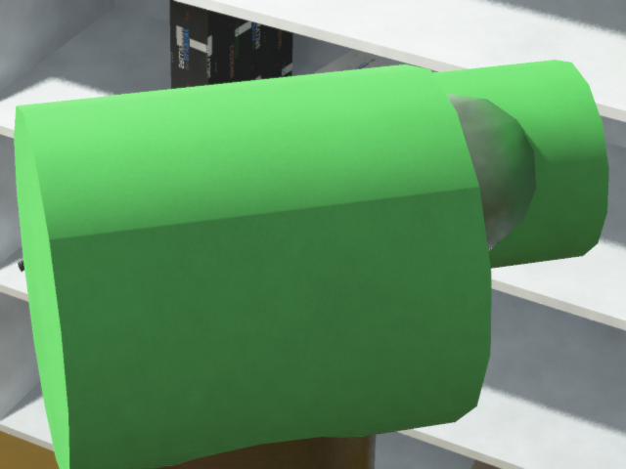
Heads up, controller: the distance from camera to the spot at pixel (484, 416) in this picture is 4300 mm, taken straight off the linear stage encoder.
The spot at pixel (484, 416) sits 4300 mm from the camera.
